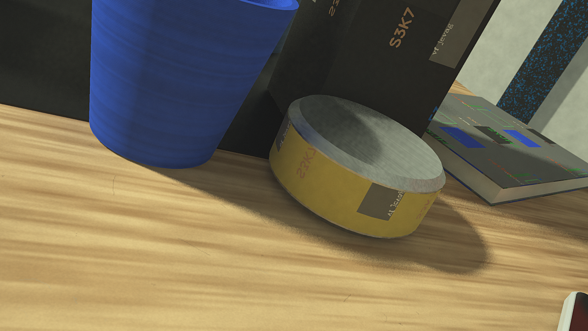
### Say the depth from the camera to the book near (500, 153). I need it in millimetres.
Roughly 380 millimetres

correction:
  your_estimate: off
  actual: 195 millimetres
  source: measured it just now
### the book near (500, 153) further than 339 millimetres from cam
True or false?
False

